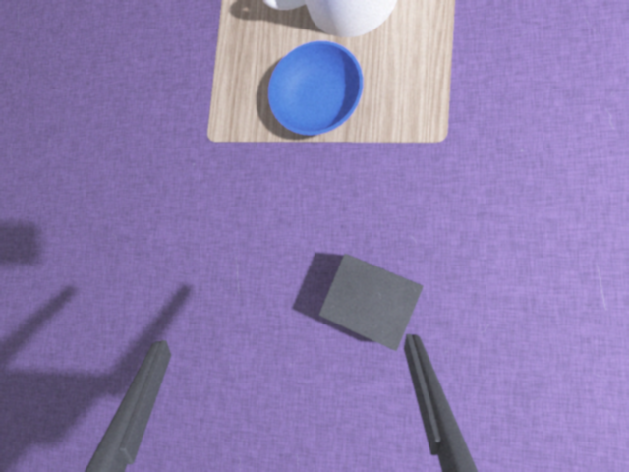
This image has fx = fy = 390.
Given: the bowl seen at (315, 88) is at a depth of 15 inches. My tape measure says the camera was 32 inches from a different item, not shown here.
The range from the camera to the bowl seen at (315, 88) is 15 inches.
